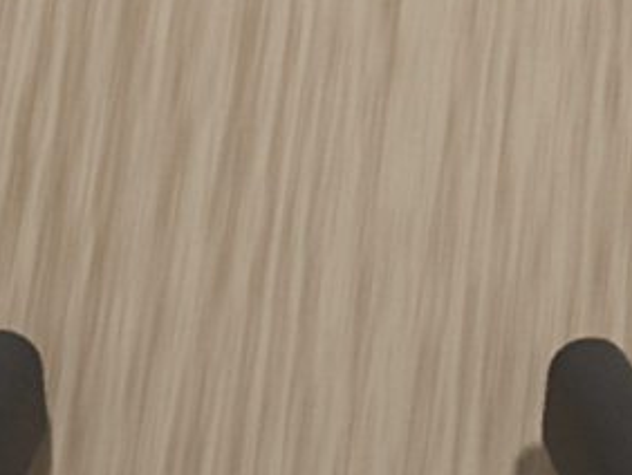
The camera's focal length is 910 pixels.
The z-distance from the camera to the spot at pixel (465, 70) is 0.147 metres.
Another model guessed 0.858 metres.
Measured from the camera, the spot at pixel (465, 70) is 0.147 metres away.
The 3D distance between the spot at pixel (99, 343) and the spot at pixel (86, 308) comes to 0.006 metres.
